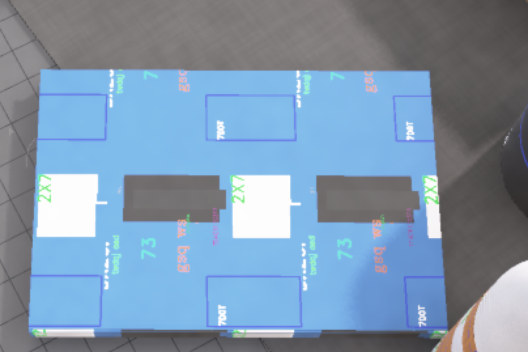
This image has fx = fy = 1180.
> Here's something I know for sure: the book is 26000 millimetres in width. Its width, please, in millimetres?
26000 millimetres can't be right. It looks like about 141 millimetres.
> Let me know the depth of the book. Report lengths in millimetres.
597 millimetres
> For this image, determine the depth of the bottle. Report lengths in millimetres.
448 millimetres
